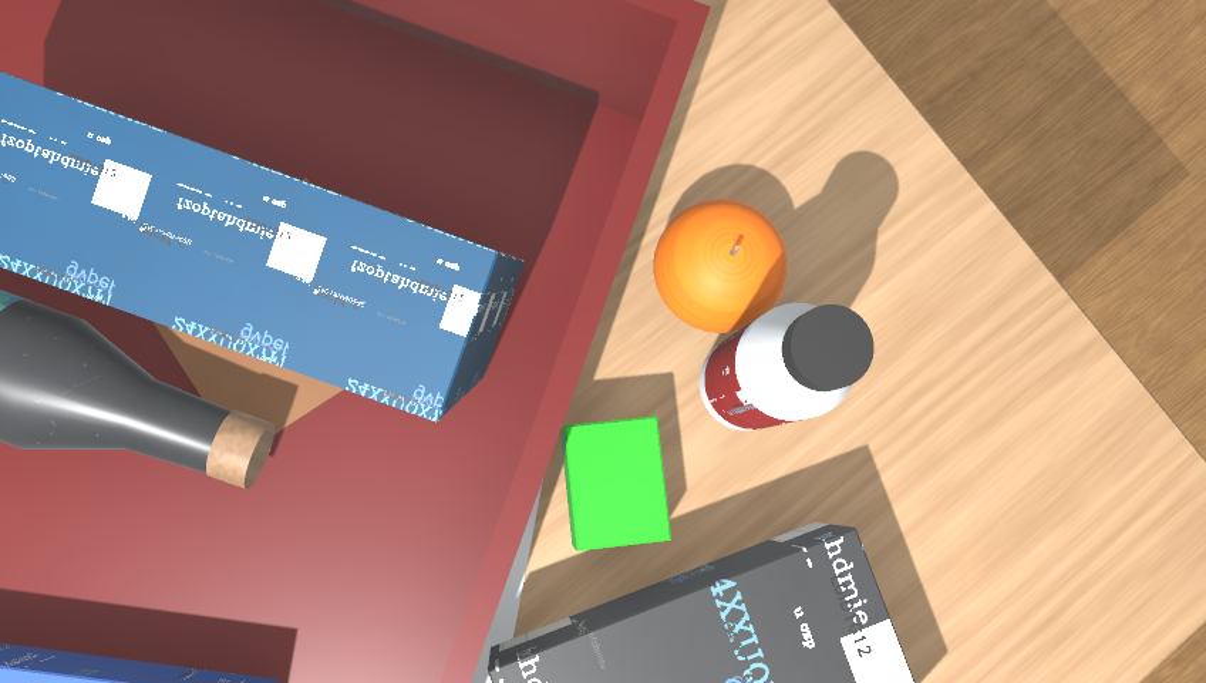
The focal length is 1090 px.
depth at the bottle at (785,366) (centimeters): 39
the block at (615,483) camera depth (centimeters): 47
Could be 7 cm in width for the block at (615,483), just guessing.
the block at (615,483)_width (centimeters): 4
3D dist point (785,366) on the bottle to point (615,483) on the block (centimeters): 11
